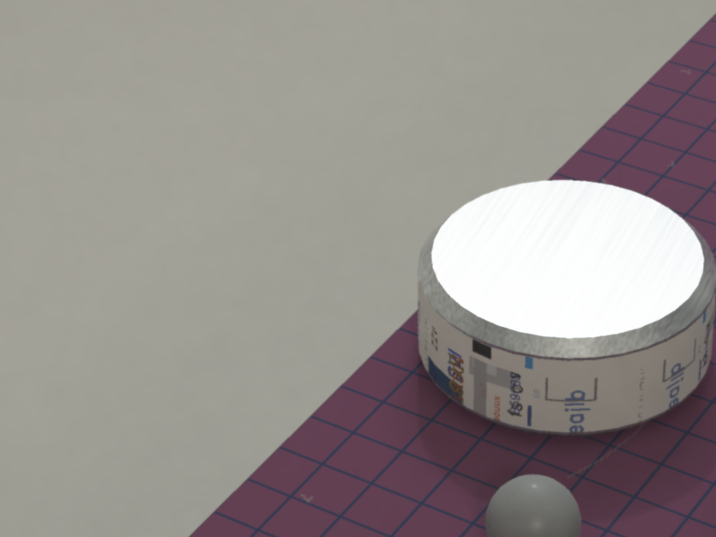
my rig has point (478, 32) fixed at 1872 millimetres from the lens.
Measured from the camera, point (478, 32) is 1872 millimetres away.
